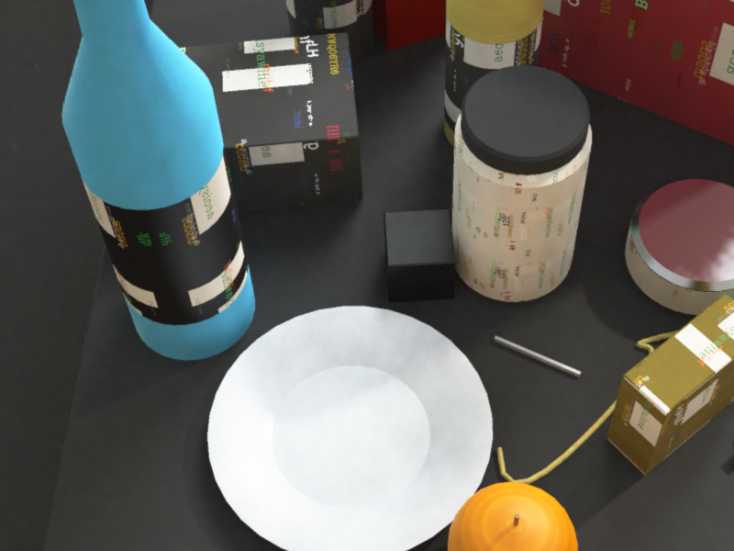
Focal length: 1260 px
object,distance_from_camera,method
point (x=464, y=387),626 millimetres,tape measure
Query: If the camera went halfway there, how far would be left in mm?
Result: 313 millimetres
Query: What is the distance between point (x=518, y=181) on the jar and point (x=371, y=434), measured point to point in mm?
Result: roughly 146 millimetres
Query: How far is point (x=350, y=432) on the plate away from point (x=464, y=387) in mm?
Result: roughly 61 millimetres
